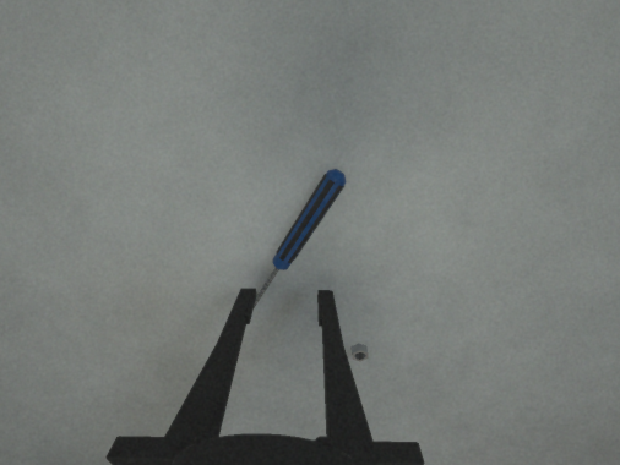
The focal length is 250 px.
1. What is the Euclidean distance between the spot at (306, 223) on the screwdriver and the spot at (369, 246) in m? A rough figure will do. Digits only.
0.05
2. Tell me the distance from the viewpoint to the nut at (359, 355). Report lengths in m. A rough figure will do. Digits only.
0.21
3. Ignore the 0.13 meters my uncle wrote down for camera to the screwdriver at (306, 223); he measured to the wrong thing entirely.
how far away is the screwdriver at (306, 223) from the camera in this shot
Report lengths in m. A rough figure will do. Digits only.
0.14
